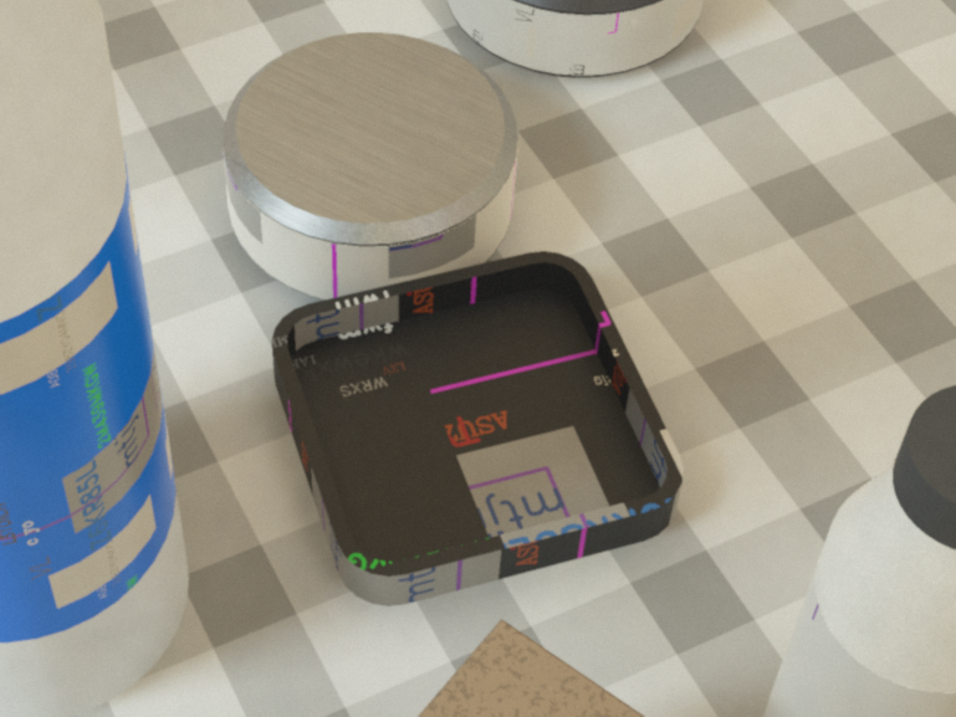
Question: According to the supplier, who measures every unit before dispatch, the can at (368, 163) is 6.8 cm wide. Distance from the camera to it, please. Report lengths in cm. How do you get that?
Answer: Physical size = 6.8 cm, as given
Edges: (227, 191), (516, 124)
Apparent size = sqrt((516 - 227)^2 + (191 - 124)^2) = 297 px
Focal length ≈ 1840 px
Distance = focal length * physical size / apparent size = 1840 * 6.8 / 297 = 42.1 cm
